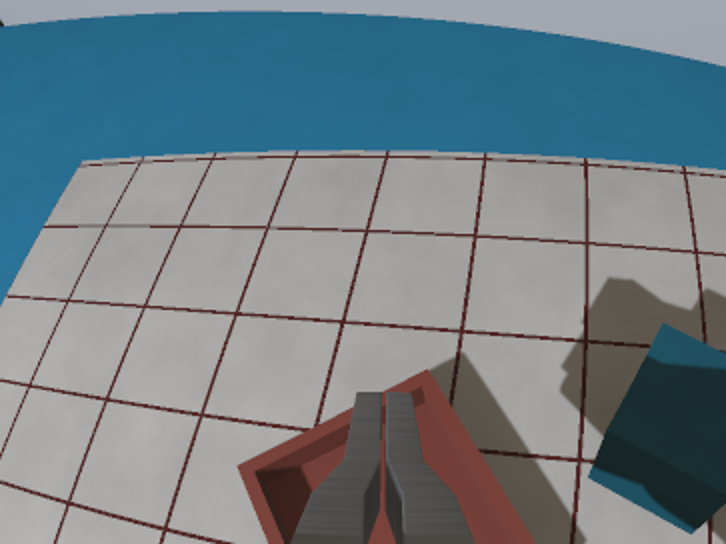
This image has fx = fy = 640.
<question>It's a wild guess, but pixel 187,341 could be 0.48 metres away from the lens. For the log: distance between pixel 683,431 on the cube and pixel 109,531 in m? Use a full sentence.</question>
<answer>Between pixel 683,431 on the cube and pixel 109,531, the distance is 0.248 metres.</answer>
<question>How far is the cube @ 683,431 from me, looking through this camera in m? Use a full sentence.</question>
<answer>Along the camera's viewing axis, the cube @ 683,431 is 0.198 metres out.</answer>
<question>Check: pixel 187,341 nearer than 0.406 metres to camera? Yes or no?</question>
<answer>yes</answer>
